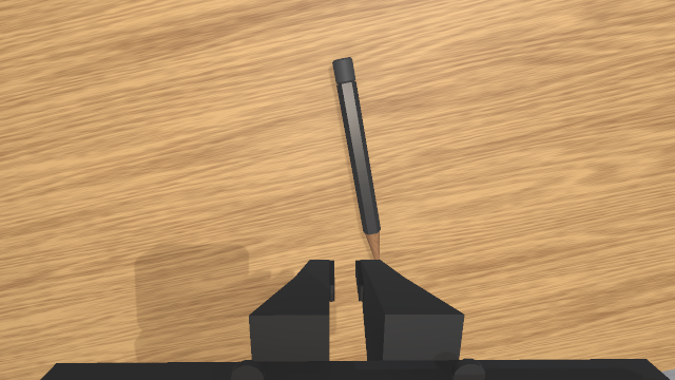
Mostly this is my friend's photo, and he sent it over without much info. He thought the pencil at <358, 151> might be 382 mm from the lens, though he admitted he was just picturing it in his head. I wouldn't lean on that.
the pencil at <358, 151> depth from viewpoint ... 203 mm
